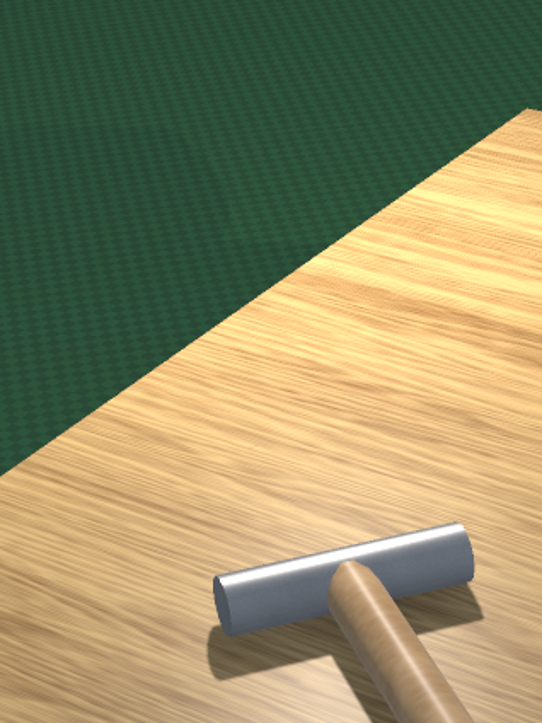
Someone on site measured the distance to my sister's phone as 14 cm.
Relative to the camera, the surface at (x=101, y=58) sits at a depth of 328 cm.
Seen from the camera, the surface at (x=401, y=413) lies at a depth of 113 cm.
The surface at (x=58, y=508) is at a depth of 107 cm.
